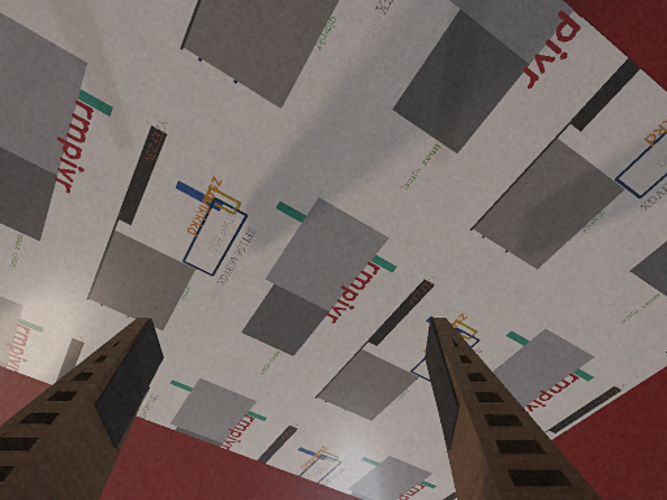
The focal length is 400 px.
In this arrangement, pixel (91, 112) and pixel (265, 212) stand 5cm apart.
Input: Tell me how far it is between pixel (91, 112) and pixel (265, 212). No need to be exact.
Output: 5cm
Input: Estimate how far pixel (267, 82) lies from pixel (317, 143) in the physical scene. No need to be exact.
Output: Approximately 2cm
